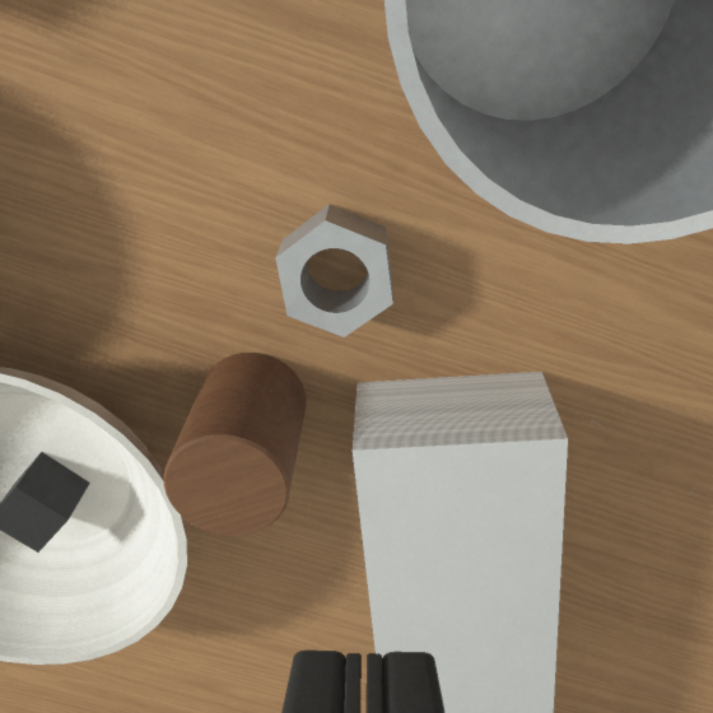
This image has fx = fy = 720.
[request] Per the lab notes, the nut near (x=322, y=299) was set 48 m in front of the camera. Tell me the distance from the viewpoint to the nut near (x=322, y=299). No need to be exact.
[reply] That 48 m doesn't fit this picture. I'd estimate 0.22 m.
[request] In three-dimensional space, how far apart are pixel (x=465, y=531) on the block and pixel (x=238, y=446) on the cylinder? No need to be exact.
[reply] About 0.08 m.
